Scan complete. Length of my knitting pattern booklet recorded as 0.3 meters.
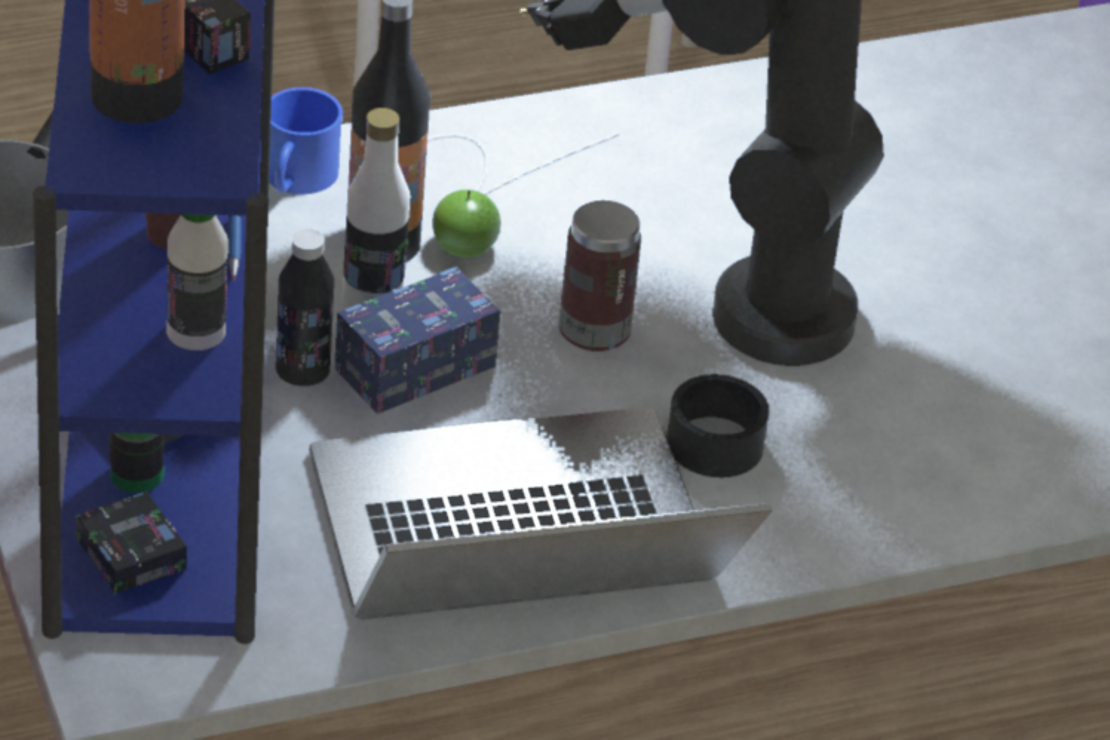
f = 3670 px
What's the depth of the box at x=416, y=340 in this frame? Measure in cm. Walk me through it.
Actual size ≈ 16.3 cm
Opposite edges: (337, 371), (495, 308)
Size in pixels = sqrt((495 - 337)^2 + (371 - 308)^2) = 170 px
Distance from the camera = focal length * actual size / size in pixels = 3670 * 16.3 / 170 = 351.9 cm
